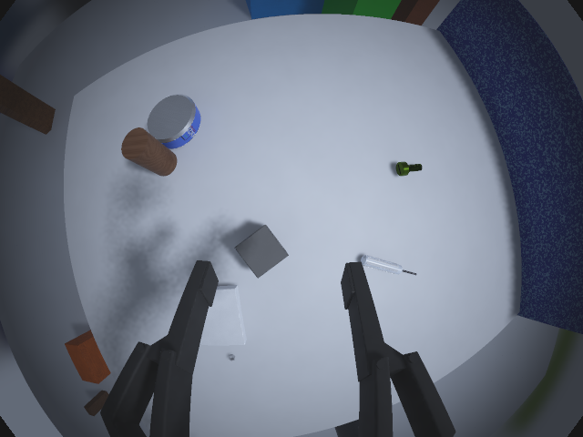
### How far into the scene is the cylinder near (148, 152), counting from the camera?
21.7 cm

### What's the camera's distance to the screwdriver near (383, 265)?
29.3 cm

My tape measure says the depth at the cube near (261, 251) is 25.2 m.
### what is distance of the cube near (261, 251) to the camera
25.2 m can't be right. It looks like about 25.2 cm.

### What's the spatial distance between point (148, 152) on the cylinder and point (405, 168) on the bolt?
35.5 cm

